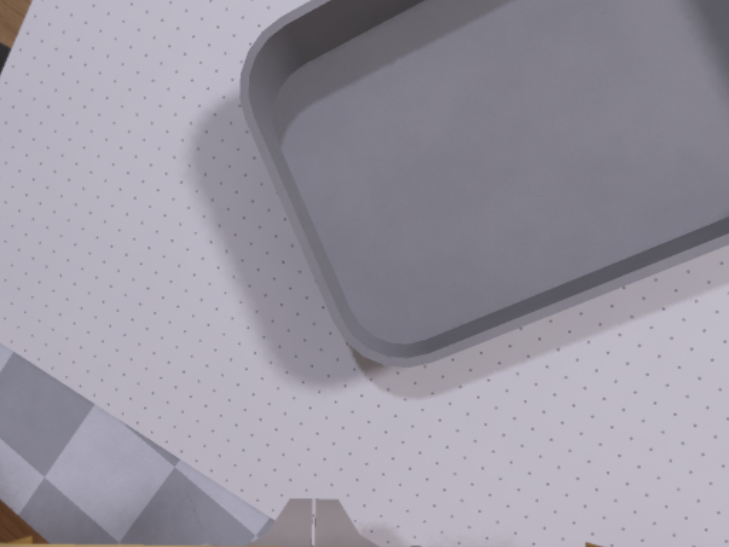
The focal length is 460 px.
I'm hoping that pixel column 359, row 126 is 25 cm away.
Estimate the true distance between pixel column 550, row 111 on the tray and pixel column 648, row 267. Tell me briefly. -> Around 7.6 cm, point to point.
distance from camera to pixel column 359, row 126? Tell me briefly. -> Maybe 20.6 cm.
